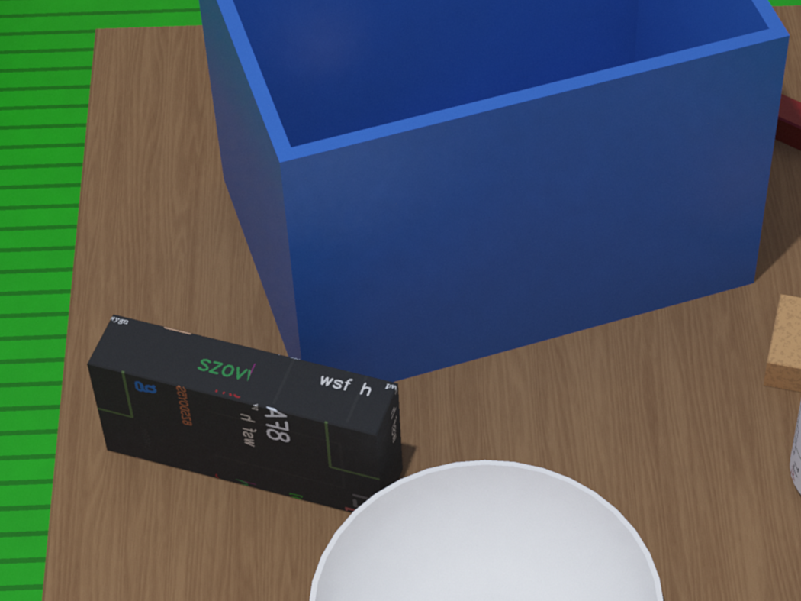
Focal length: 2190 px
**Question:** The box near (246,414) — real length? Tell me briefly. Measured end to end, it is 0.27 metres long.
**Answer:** 0.27 metres.

